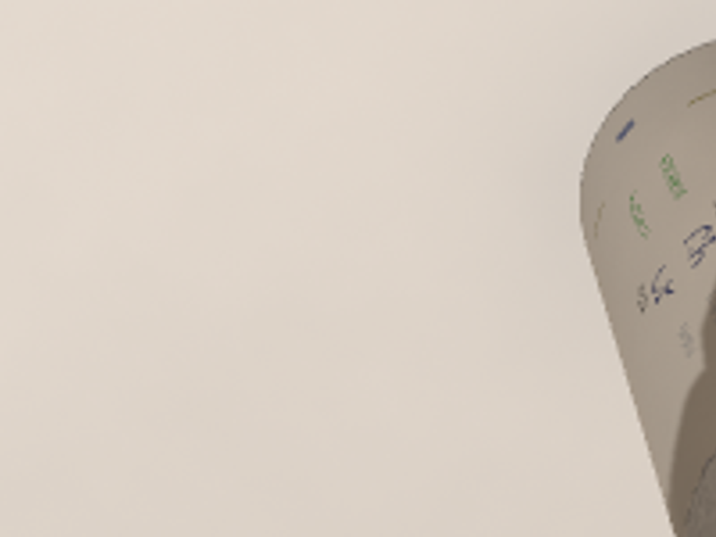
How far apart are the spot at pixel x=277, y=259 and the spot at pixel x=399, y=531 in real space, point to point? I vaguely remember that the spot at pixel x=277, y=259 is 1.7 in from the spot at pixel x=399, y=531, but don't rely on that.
That's roughly 3 in.
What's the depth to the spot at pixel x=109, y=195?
It's about 14.3 in away.
